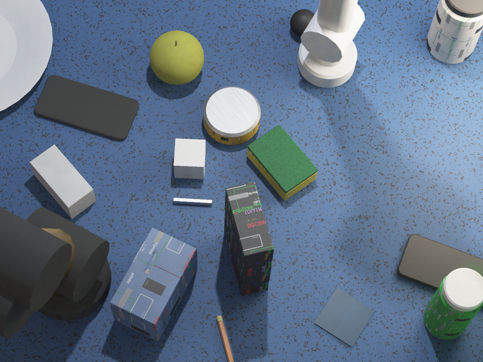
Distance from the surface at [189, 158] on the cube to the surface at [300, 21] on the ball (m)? 0.29 m
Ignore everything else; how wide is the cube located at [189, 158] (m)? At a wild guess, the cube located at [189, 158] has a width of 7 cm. 0.04 m
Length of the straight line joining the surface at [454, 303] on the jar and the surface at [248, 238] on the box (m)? 0.28 m
